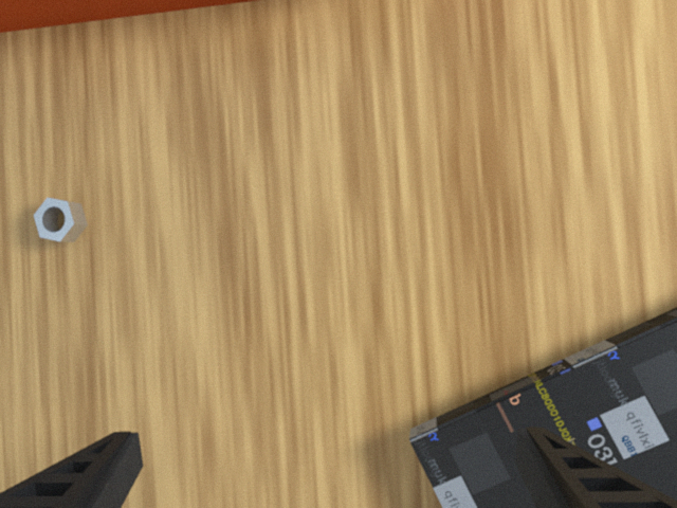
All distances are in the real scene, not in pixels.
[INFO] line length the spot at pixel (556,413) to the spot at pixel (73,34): 0.23 m
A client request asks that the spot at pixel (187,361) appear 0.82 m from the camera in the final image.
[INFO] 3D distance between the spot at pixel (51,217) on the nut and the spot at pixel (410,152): 0.15 m
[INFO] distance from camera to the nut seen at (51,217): 0.21 m
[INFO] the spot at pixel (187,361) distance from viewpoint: 0.21 m
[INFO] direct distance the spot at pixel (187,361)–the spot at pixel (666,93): 0.2 m
